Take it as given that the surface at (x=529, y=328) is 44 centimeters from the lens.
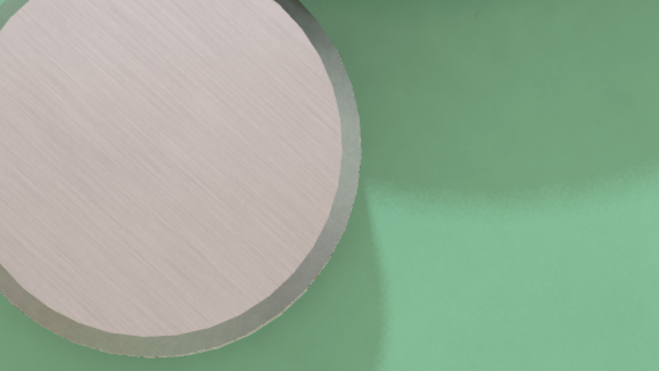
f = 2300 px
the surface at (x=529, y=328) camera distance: 44 centimeters
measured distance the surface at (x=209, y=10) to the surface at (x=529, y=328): 8.8 centimeters
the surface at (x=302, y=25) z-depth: 41.2 centimeters
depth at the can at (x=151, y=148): 40.9 centimeters
